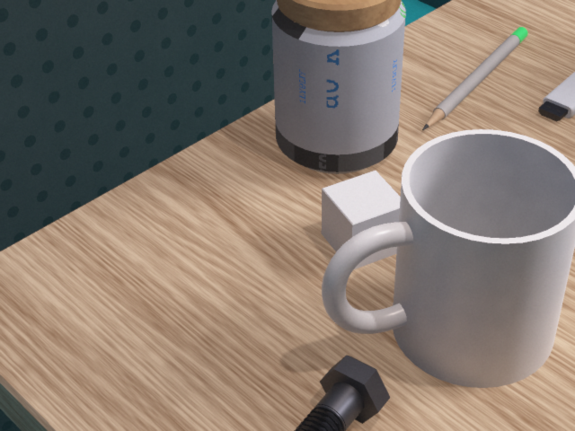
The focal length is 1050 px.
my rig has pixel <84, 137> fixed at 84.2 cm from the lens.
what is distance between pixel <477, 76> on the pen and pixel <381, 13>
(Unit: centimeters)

13.4

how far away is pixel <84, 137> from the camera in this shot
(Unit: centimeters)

84.2

